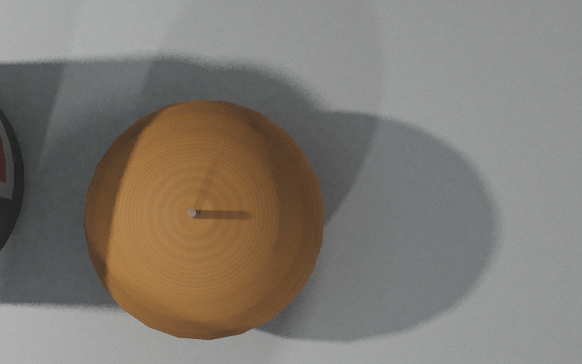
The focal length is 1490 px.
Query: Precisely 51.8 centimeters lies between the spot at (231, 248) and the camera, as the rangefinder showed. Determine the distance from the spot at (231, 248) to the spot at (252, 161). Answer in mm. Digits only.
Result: 32
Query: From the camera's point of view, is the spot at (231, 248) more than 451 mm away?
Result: yes
